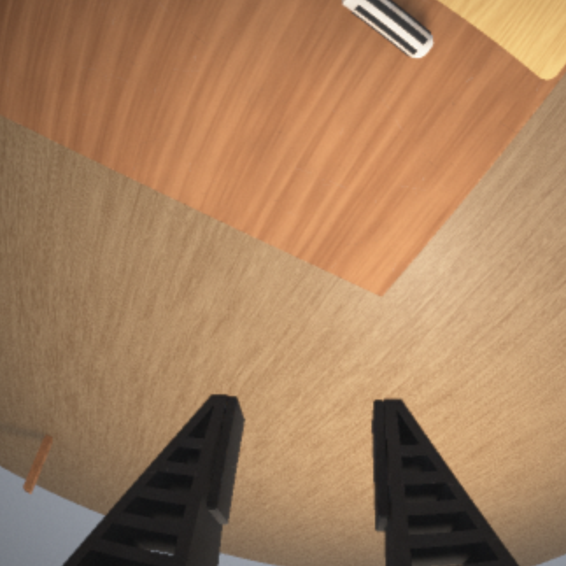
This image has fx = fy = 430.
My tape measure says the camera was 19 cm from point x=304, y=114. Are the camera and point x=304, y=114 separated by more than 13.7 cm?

Yes.

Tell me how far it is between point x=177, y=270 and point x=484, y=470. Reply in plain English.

Straight line: 130.5 cm.

